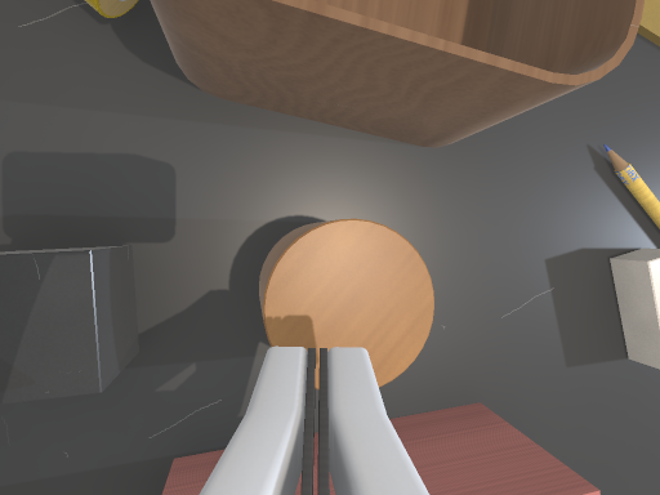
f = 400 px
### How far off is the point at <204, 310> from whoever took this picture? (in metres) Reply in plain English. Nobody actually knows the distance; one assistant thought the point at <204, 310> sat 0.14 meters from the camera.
The point at <204, 310> sits 0.171 meters from the camera.

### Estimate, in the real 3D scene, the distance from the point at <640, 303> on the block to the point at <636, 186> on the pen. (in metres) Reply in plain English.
The straight-line distance between the point at <640, 303> on the block and the point at <636, 186> on the pen is 0.06 meters.

